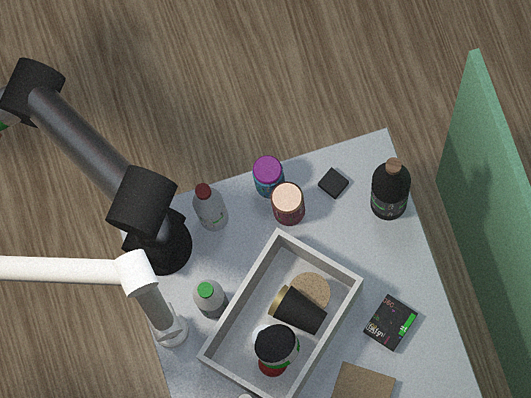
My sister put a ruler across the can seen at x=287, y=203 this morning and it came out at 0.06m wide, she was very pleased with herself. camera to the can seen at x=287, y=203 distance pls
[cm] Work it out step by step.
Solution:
Real span ≈ 6.0 cm, as given
Opposite edges: (272, 205), (304, 201)
Apparent span = √((304 − 272)² + (205 − 201)²) = 32 px
Focal length ≈ 1350 px
Distance from the camera = focal length × real span / apparent span = 1350 × 6.0 / 32 = 253.1 cm
